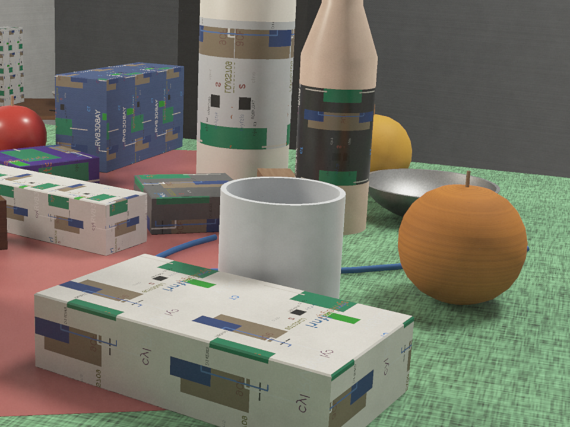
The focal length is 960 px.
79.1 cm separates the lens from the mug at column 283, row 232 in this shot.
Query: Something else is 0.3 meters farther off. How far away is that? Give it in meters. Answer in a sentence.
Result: It works out to 1.091 meters.
